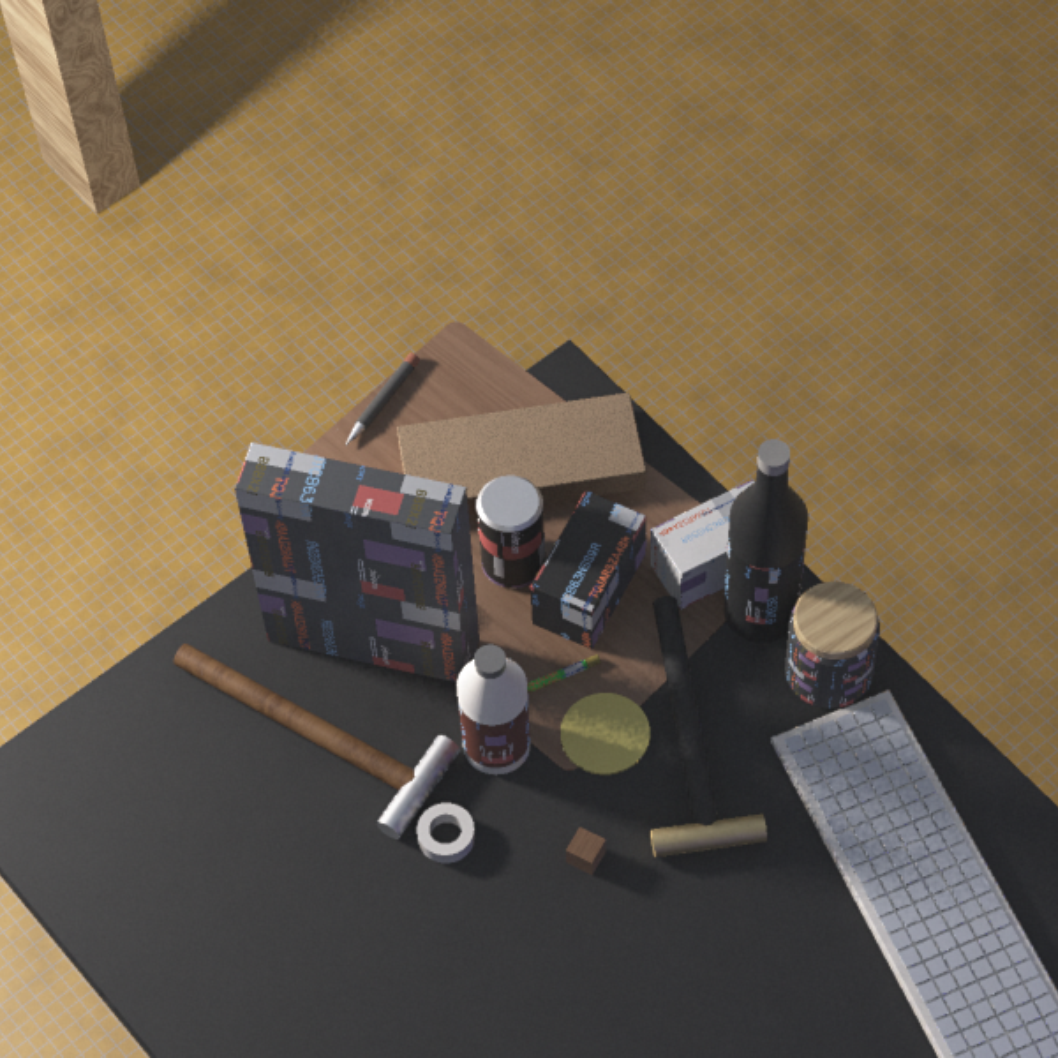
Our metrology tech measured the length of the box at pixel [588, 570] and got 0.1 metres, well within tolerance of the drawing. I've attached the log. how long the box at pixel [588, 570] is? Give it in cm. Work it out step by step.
True span = 10.0 cm, as given
Answer: 10.0 cm
